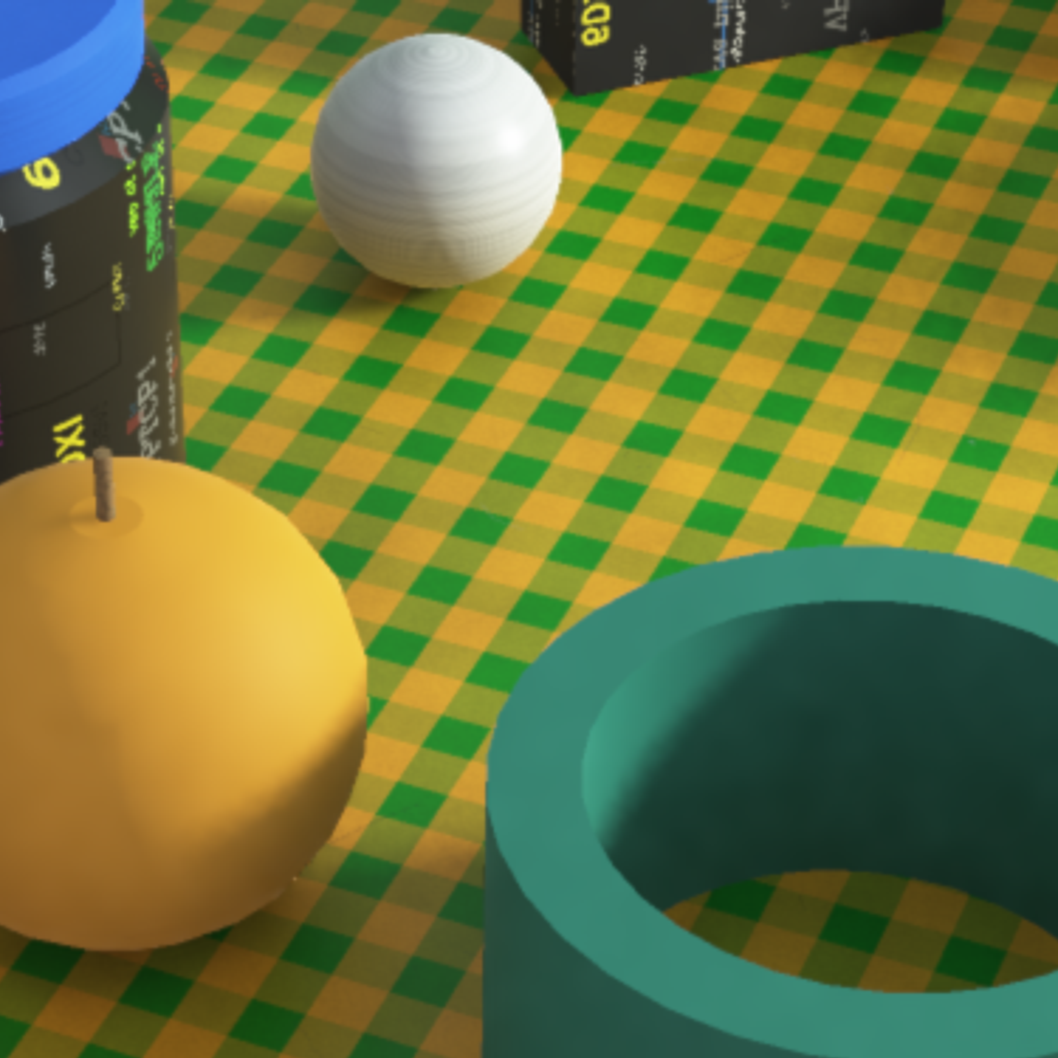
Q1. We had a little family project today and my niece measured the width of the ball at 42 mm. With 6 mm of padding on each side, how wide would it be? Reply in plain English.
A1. That would be 54 mm.

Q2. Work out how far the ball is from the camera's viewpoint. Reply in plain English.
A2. Depth: 631 mm.

